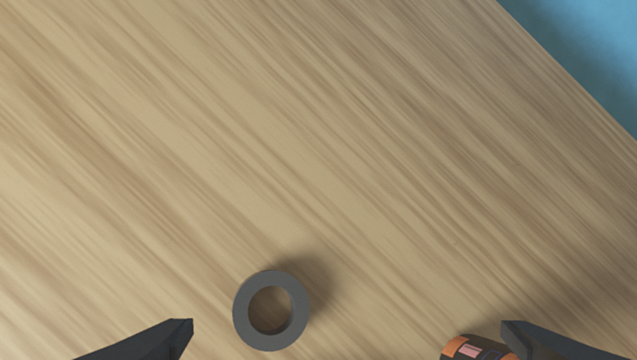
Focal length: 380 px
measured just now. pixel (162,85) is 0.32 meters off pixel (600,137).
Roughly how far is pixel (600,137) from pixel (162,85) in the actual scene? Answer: 0.32 meters
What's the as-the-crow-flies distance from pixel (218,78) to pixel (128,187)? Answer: roughly 0.08 meters
